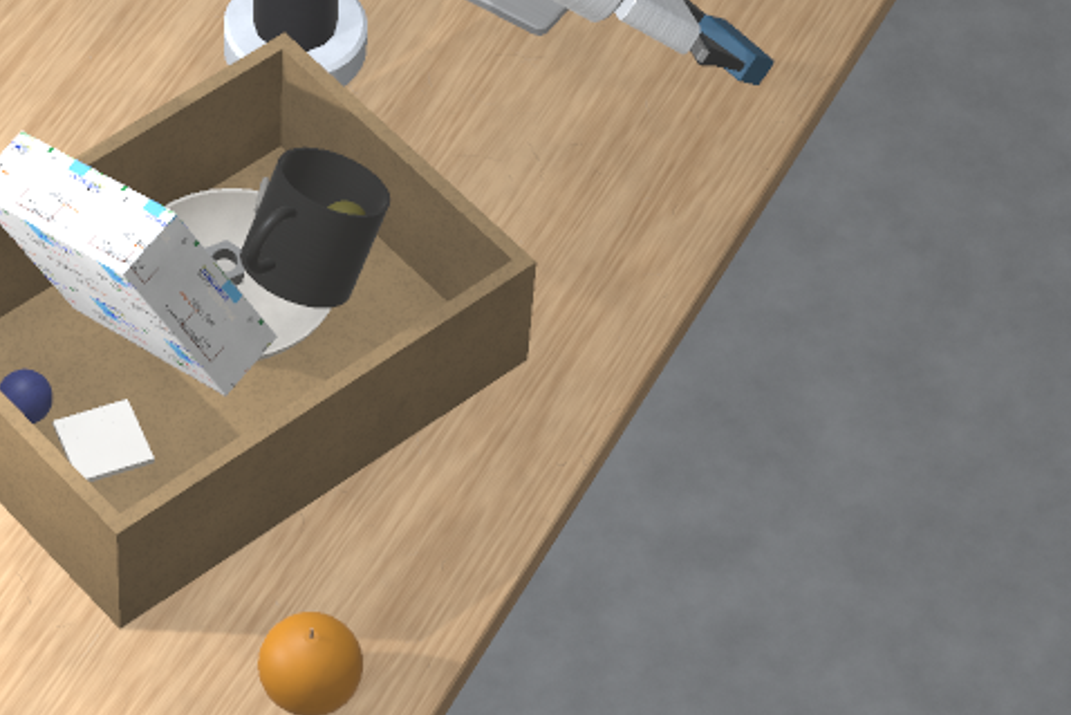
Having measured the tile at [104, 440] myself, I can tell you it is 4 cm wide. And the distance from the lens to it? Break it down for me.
Physical size ≈ 4.0 cm, as given
Edge pixels: (67, 453), (139, 430)
Apparent size = √((139 − 67)² + (453 − 430)²) = 76 px
Focal length ≈ 4140 px
Distance from the camera = focal length × physical size ÷ apparent size = 4140 × 4.0 ÷ 76 = 217.9 cm
